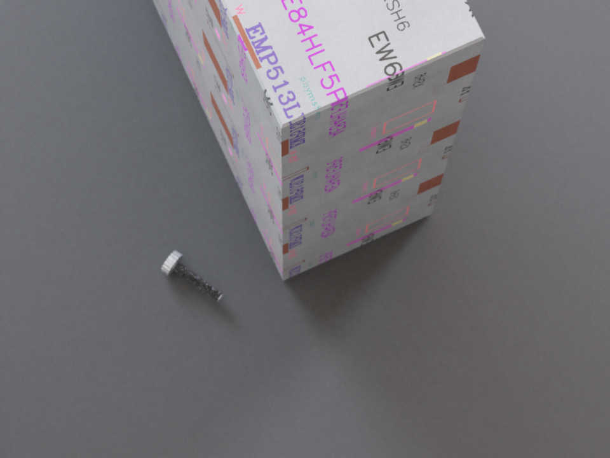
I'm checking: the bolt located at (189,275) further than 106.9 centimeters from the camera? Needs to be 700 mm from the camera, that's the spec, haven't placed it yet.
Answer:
no
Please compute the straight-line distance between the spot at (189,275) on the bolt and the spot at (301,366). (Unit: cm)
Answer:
5.5 centimeters
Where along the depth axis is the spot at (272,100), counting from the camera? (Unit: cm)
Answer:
Looks like 57.5 centimeters.
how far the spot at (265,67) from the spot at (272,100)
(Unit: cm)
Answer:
About 1 centimeter, straight-line.
